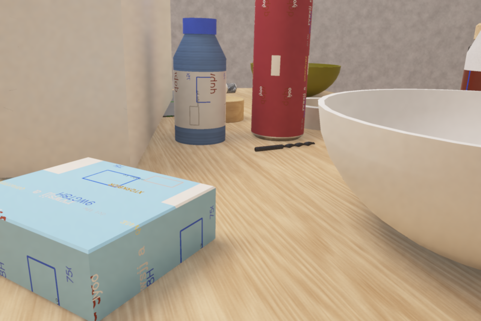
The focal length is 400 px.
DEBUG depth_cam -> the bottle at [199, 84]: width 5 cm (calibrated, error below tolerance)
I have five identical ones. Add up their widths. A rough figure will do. 25 cm
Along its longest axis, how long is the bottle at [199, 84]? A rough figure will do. ~12 cm
